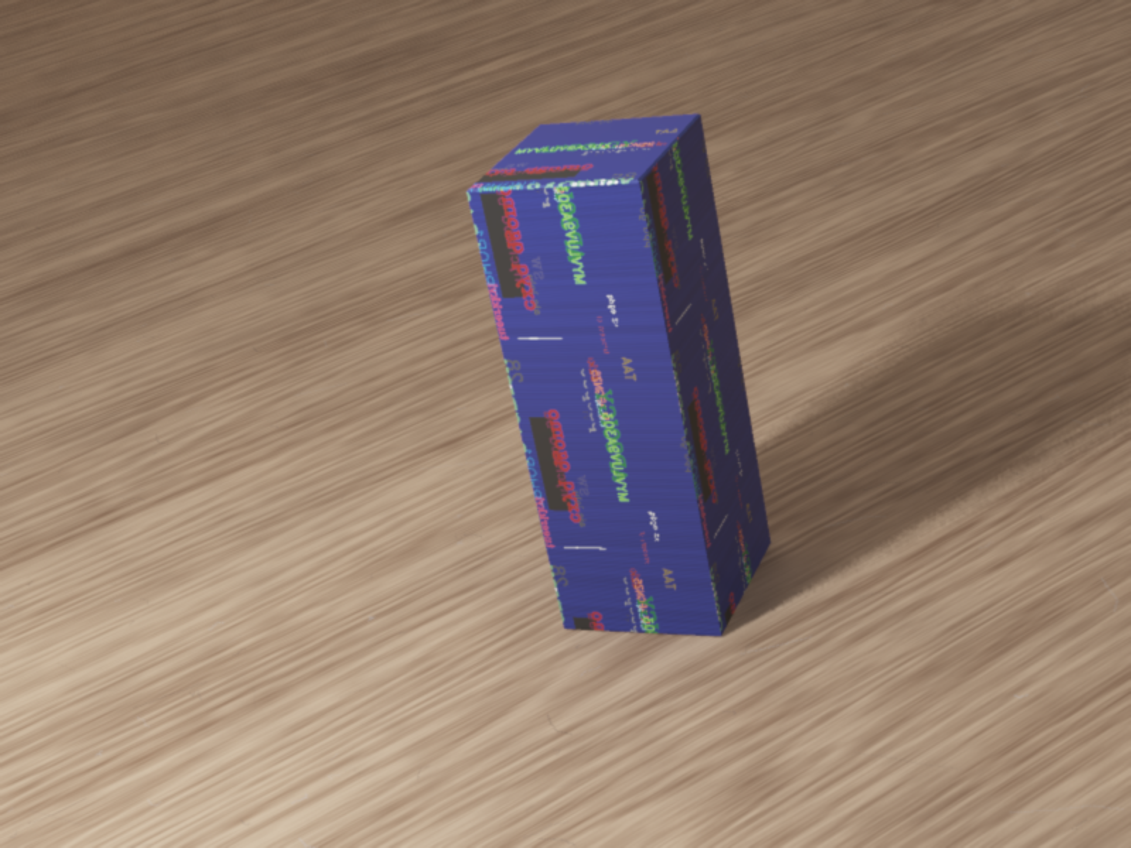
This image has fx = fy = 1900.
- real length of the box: 20.5 cm
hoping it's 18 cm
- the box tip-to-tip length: 20.5 cm
